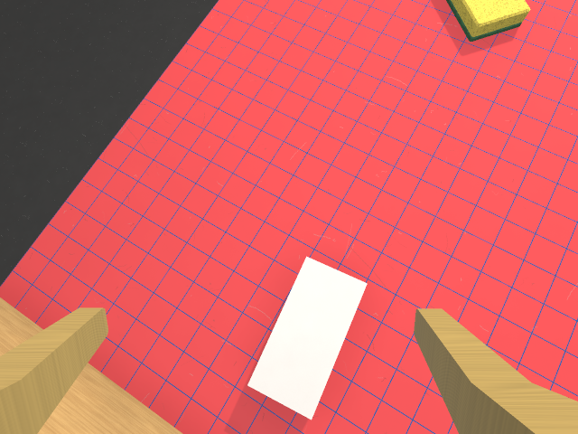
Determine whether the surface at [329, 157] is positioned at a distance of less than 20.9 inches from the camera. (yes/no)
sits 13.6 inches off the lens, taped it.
yes
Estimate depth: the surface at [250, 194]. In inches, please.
about 13.4 inches
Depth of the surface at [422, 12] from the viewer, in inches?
about 15.1 inches
